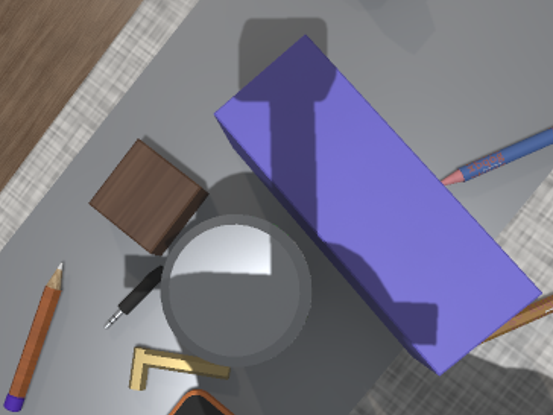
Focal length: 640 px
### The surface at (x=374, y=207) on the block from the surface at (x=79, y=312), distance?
181 millimeters

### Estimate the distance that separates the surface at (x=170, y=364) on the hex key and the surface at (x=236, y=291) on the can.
141 millimeters

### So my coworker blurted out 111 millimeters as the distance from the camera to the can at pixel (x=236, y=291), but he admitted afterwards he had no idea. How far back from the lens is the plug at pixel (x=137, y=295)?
344 millimeters

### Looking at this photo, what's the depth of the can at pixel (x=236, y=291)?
216 millimeters

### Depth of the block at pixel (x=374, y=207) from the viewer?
277 millimeters

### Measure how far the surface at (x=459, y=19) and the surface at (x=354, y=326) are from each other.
175 millimeters

